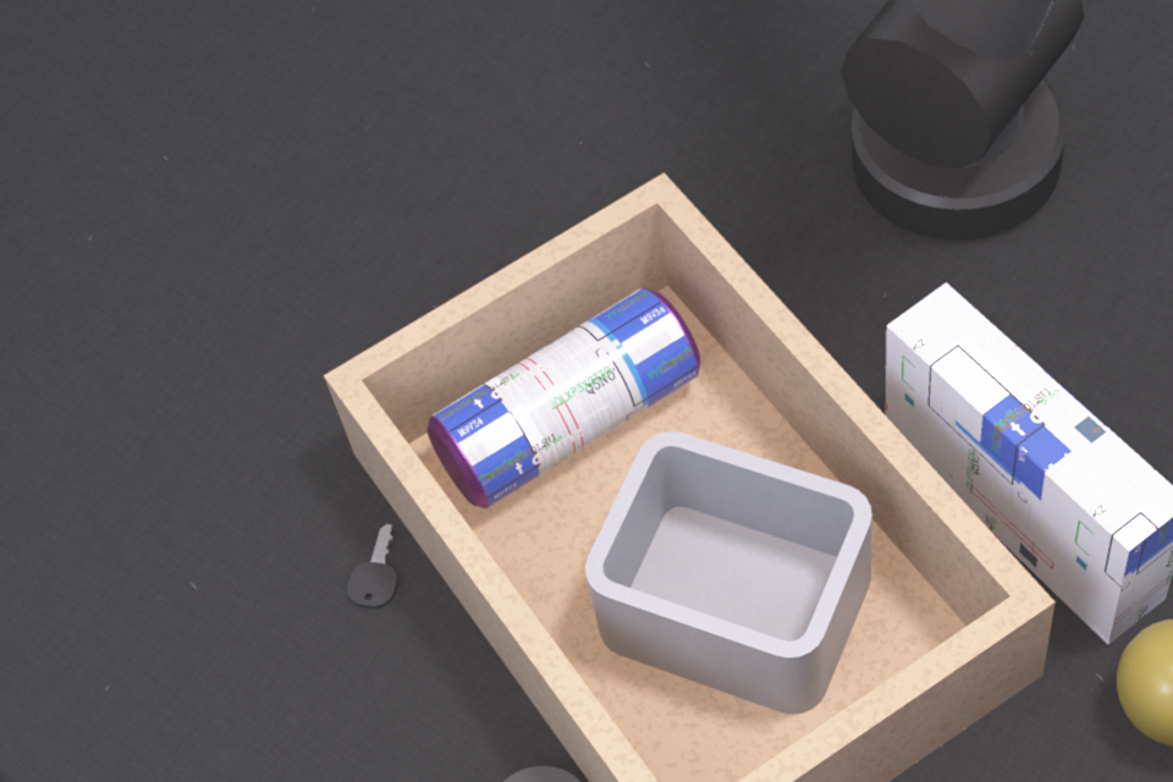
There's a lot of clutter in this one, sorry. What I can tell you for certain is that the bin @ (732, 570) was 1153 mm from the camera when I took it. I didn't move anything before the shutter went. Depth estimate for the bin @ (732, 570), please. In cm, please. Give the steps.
Depth = 115.3 cm (given)
So the depth is 115.3 cm.
